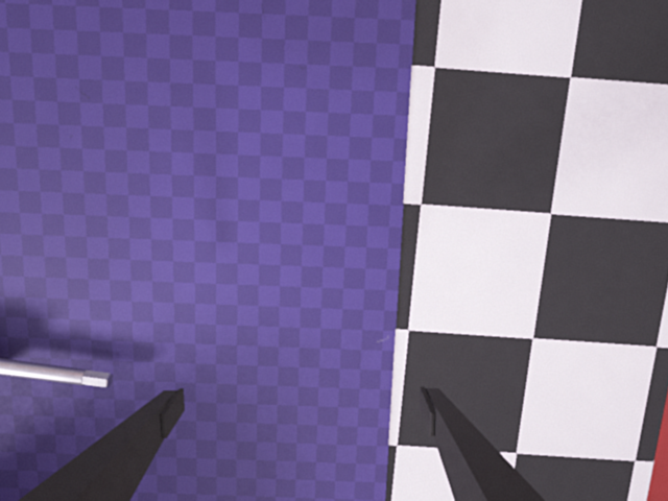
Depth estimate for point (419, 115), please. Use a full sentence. Along the camera's viewing axis, point (419, 115) is 18.1 centimetres out.
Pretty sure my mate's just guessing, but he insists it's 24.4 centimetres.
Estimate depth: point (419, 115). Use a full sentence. Measured from the camera, point (419, 115) is 18.1 centimetres away.
